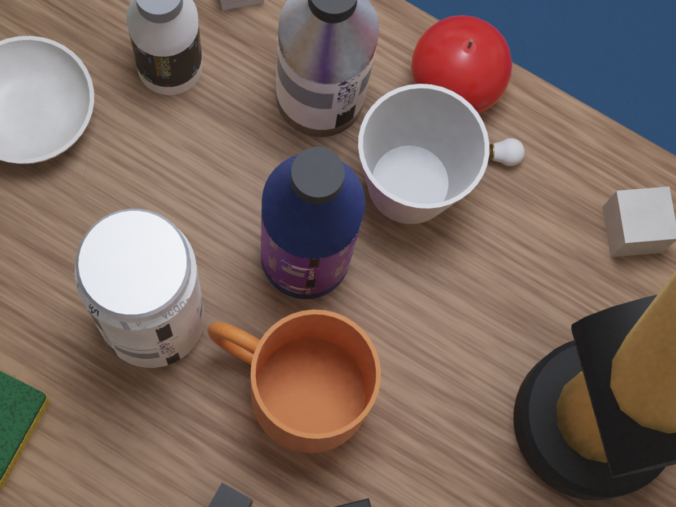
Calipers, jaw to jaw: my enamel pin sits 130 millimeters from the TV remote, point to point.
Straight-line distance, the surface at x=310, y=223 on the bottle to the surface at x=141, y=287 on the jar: 104 millimeters.
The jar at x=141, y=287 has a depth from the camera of 721 millimeters.
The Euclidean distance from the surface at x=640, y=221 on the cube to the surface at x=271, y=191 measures 272 millimeters.
